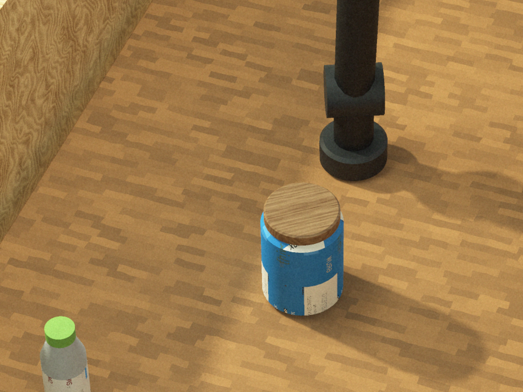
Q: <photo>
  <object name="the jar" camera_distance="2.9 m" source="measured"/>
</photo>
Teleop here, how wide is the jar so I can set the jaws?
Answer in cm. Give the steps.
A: Distance from the camera ≈ 290.0 cm, as given
Endpoints: (261, 249), (343, 249)
Span in pixels = 343 - 261 = 82 px
Focal length ≈ 2280 px
Actual span = distance from the camera · span in pixels / focal length = 290.0 · 82 / 2280 = 10.4 cm
